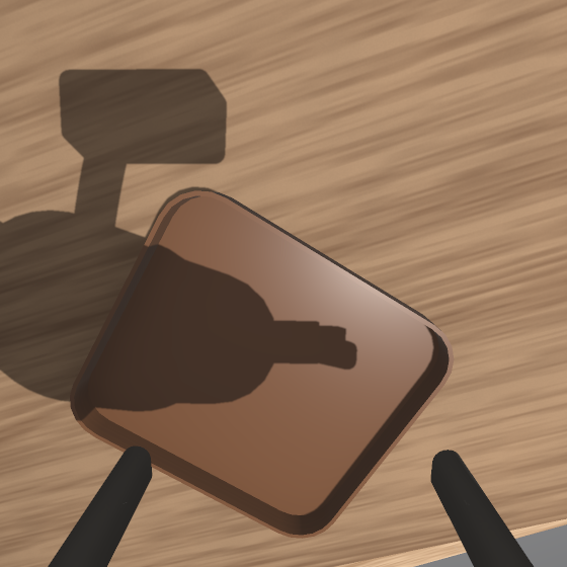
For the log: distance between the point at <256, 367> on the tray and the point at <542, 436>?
Just about 0.154 m.
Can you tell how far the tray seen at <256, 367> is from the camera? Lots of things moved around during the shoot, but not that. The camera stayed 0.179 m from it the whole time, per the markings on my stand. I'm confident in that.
0.179 m.
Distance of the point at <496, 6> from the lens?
It's 0.142 m away.
